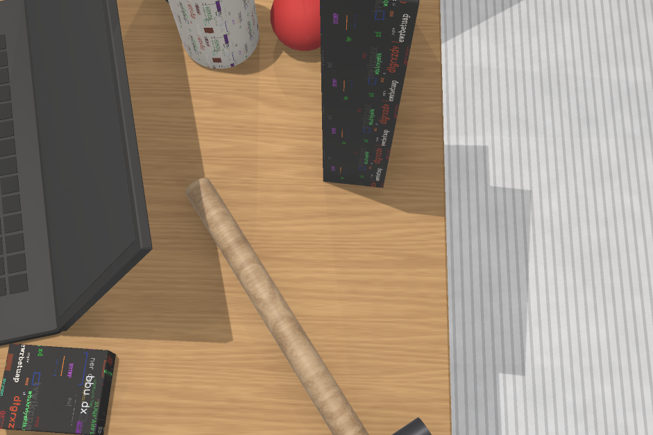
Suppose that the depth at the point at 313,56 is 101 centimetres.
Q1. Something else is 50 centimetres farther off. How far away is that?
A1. 151 centimetres

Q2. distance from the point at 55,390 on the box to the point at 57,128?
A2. 30 centimetres

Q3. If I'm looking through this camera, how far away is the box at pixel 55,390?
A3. 84 centimetres

